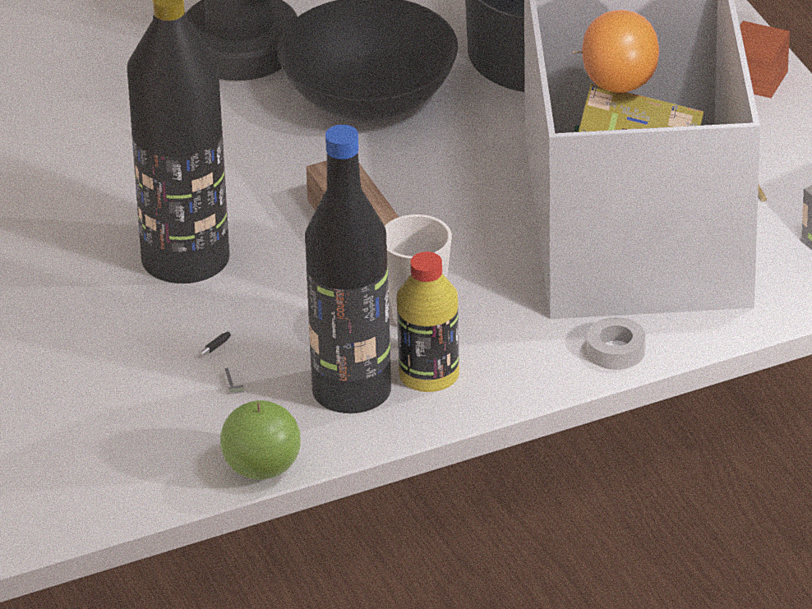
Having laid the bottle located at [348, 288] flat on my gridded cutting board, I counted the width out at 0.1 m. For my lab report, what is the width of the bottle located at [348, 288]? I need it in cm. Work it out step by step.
Actual size = 10.0 cm (from the question)
There's nothing to calculate: the width is 10.0 cm.
